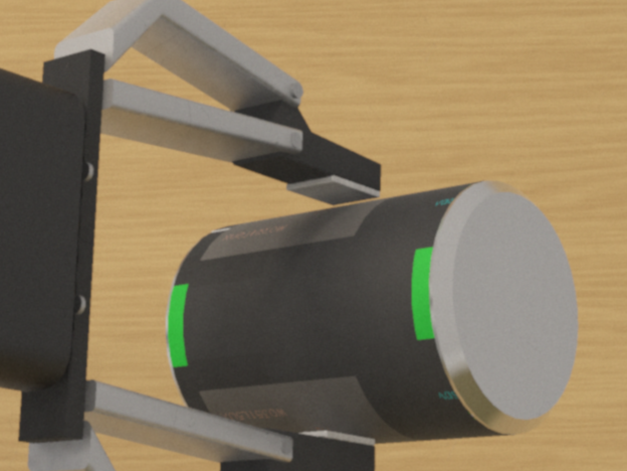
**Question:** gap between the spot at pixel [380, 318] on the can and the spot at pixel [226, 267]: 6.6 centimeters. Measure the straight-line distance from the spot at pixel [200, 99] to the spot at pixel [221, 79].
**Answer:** 119.8 centimeters.

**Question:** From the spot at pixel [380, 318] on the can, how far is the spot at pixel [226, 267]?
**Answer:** 6.6 centimeters.

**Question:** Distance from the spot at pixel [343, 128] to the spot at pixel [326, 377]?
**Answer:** 118.1 centimeters.

